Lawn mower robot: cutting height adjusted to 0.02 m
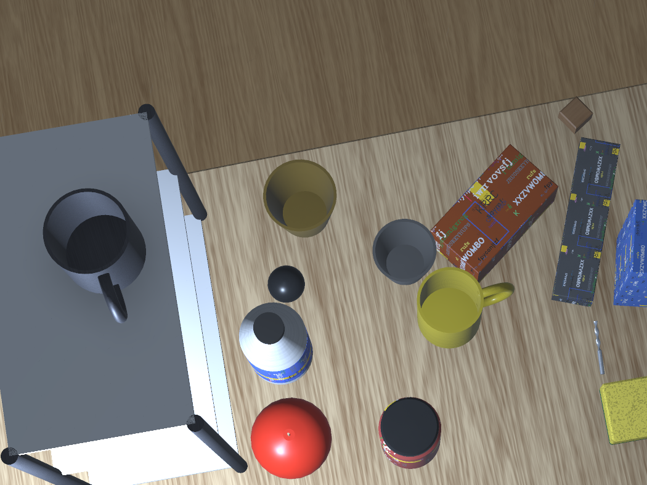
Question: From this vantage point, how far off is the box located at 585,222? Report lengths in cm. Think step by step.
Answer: Physical size ≈ 17.7 cm
Endpoints: (571, 303), (600, 141)
Size in pixels = sqrt((600 - 571)^2 + (303 - 141)^2) = 165 px
Focal length ≈ 2080 px
Distance = focal length * physical size / size in pixels = 2080 * 17.7 / 165 = 223.1 cm
